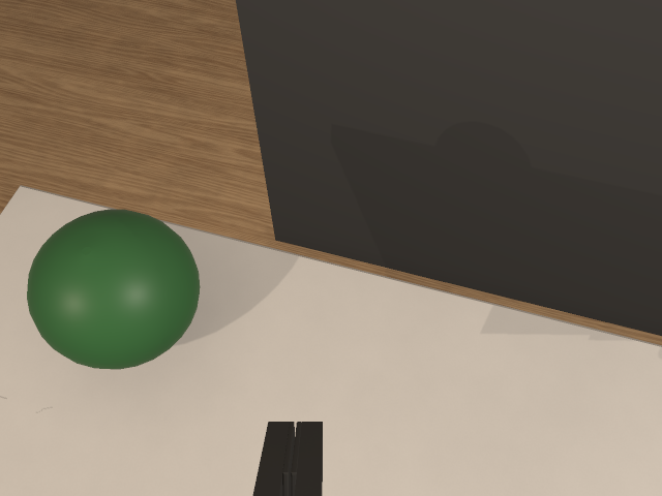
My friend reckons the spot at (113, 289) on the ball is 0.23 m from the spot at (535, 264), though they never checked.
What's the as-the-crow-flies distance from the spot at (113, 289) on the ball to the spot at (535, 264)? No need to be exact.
0.81 m.

